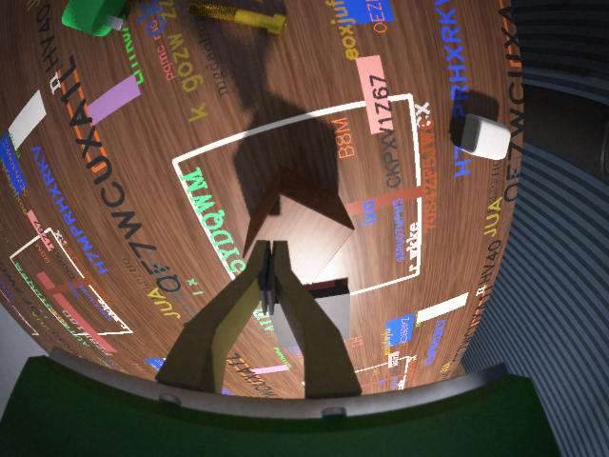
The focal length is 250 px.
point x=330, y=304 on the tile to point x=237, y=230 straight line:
90 mm
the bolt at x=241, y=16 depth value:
84 mm
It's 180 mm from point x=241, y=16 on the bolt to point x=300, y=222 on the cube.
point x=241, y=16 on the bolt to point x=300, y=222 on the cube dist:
180 mm
